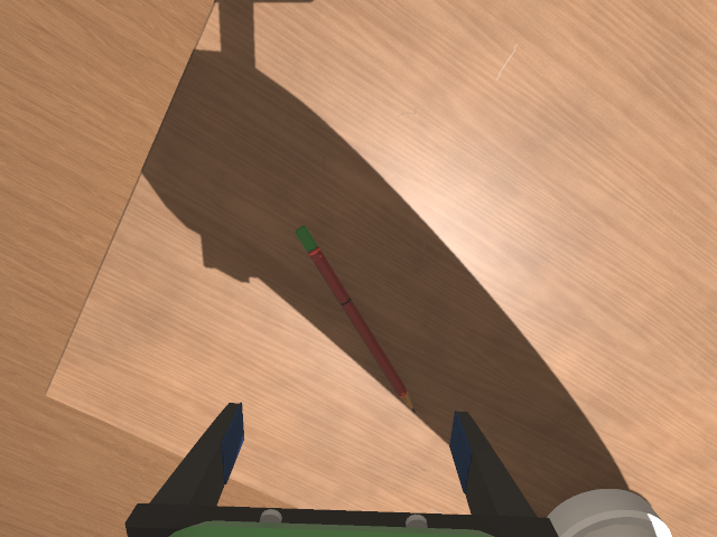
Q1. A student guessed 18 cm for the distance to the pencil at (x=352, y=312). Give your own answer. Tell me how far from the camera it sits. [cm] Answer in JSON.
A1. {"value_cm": 22.1}

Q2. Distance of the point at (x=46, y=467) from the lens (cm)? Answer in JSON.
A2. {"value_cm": 111.7}

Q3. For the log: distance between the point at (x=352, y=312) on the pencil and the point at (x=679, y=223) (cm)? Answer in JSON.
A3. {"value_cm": 19.7}

